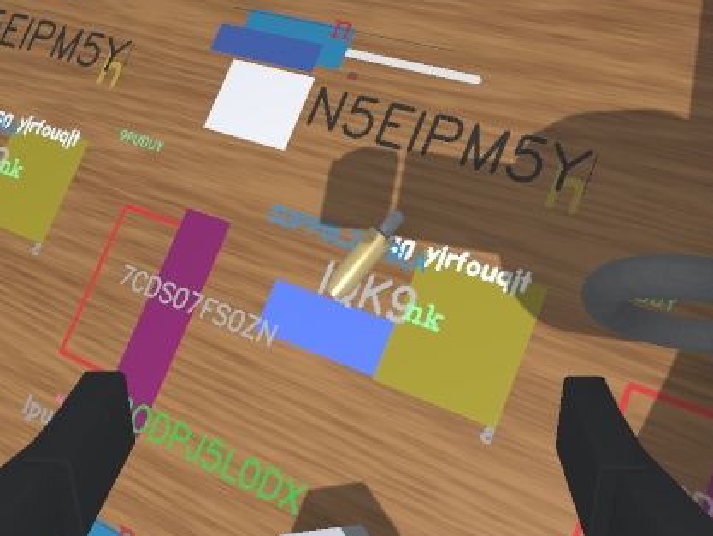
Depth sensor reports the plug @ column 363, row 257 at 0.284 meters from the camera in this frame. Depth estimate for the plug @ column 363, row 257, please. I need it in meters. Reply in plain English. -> Using the given value, 0.284 meters.
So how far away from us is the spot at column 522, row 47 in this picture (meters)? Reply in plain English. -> The camera is 0.294 meters from the spot at column 522, row 47.
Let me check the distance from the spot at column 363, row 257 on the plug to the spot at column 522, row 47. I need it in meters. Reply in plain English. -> I get 0.103 meters.
